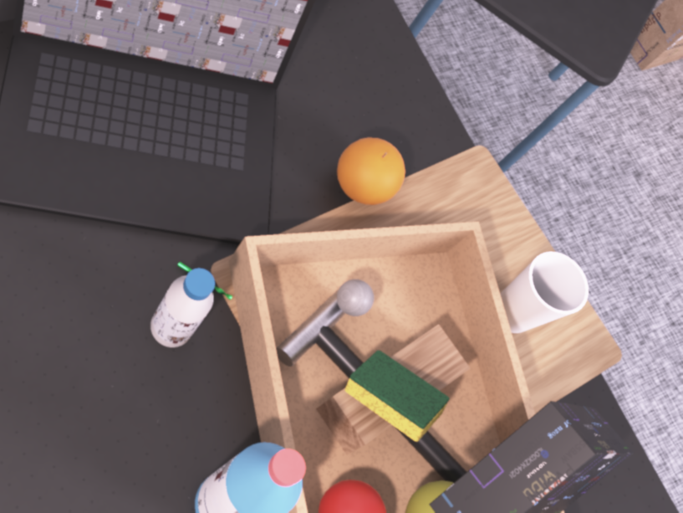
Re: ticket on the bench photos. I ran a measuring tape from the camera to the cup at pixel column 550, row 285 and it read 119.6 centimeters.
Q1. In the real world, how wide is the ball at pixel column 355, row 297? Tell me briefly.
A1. 4.1 centimeters

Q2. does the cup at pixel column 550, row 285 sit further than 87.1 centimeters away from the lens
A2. yep

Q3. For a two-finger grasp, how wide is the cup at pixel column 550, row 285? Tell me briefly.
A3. 10 centimeters

